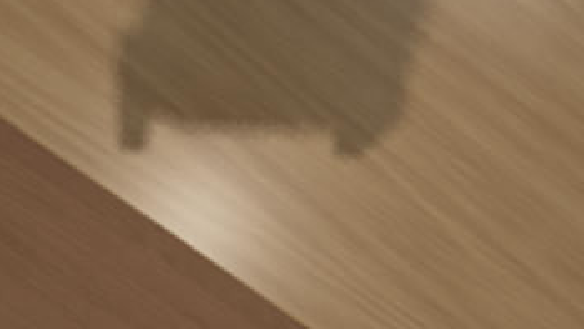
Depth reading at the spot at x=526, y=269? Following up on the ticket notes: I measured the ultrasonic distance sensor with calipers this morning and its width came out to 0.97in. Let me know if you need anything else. 10.6in
